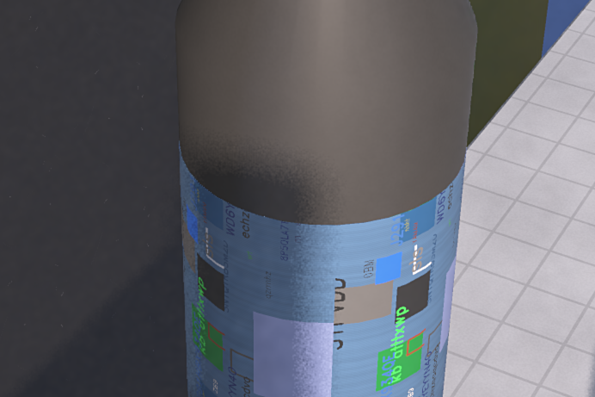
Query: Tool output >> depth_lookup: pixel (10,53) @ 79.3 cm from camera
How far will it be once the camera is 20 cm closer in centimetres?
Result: 59.3 cm
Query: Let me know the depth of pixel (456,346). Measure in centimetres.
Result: 64.2 cm
